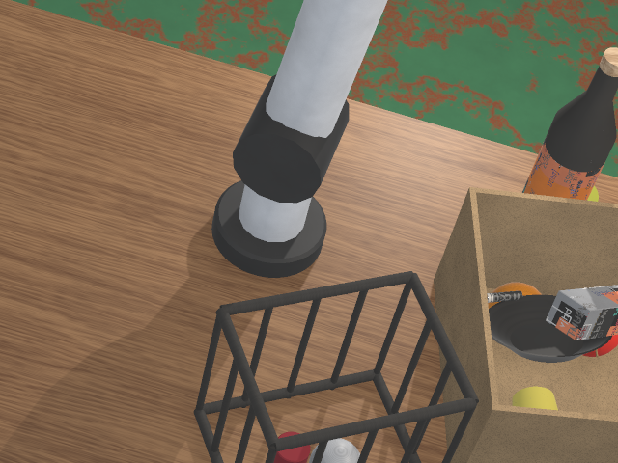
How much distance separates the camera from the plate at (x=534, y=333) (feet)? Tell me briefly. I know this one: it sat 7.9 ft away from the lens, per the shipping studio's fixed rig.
It's 7.9 ft away.

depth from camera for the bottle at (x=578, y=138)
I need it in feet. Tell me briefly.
Depth: 8.1 ft.

